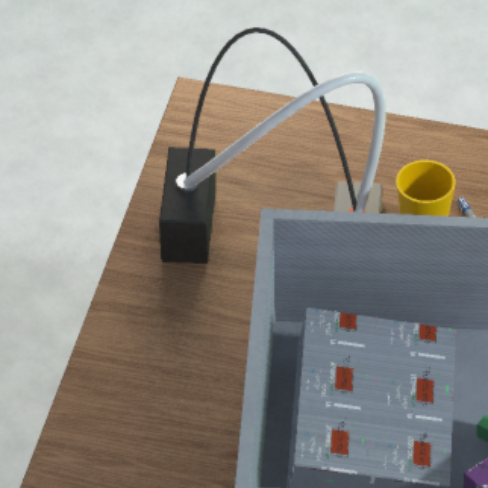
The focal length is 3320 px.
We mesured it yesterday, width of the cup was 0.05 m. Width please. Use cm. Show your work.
Actual size ≈ 5.0 cm, as given
There's nothing to calculate: the width is 5.0 cm.
